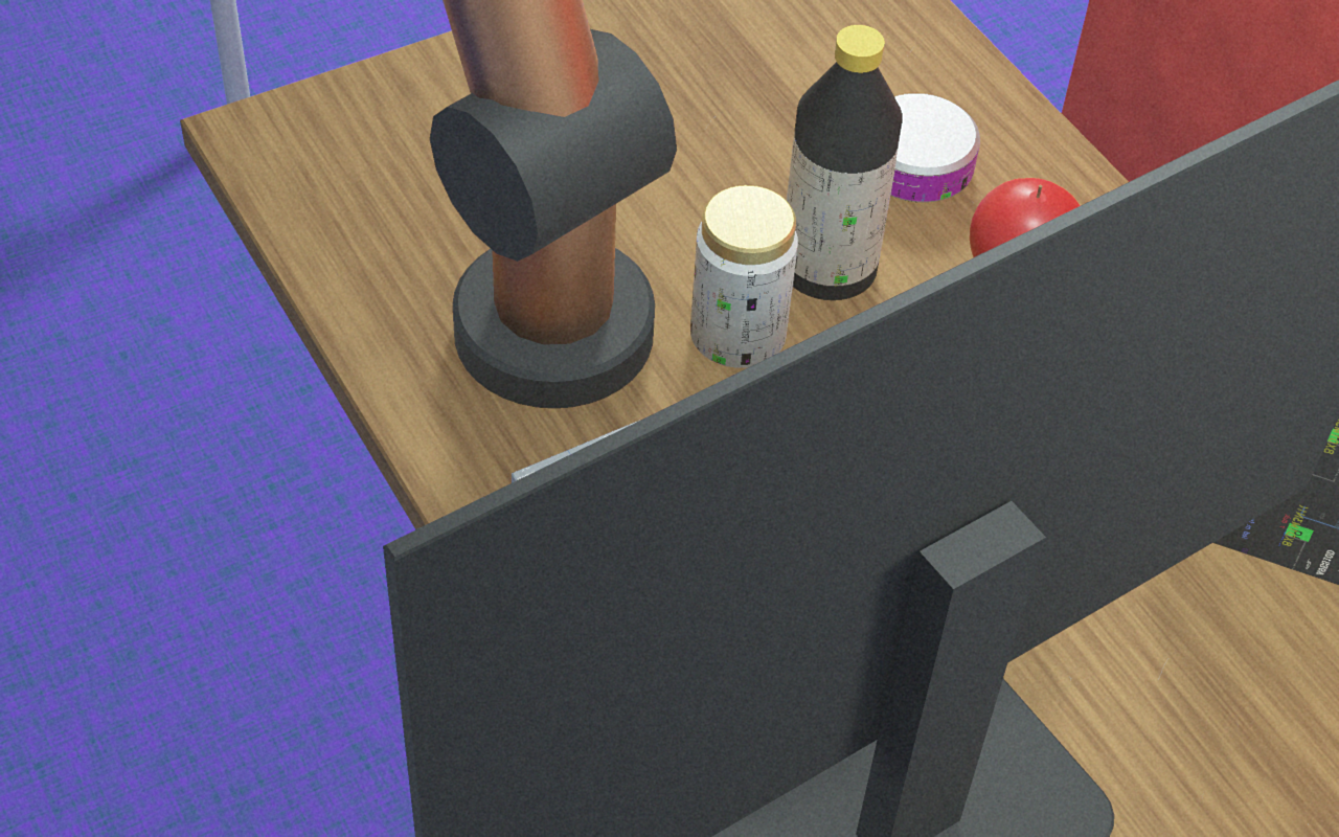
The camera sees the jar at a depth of 1.32 meters.
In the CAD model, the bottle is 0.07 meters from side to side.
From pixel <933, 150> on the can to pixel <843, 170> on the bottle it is 0.17 meters.
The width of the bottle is 0.07 meters.
